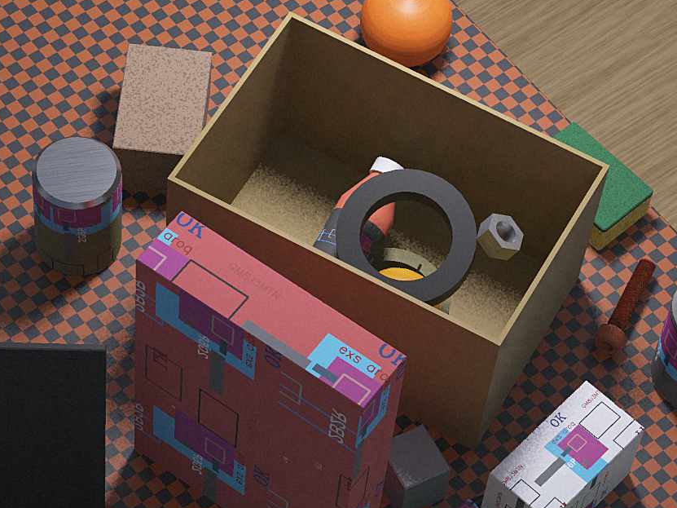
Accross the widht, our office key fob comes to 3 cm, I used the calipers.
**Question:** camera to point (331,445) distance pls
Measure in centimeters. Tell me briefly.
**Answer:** Close to 187 cm.

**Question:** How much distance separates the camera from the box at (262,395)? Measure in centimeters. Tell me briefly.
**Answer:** The box at (262,395) sits about 188 cm away.

